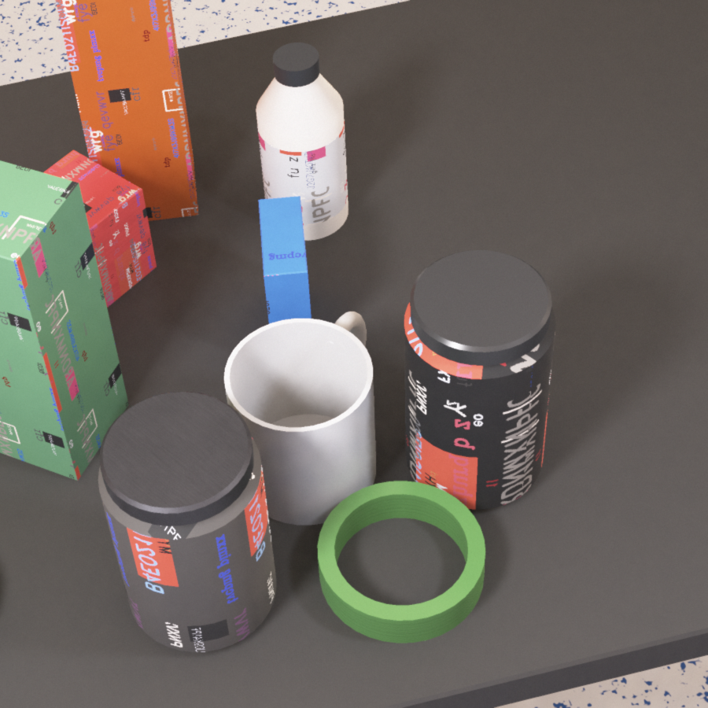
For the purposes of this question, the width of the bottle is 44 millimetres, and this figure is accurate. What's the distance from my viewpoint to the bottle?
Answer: That's 781 millimetres.
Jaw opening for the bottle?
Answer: Using the given value, 44 millimetres.
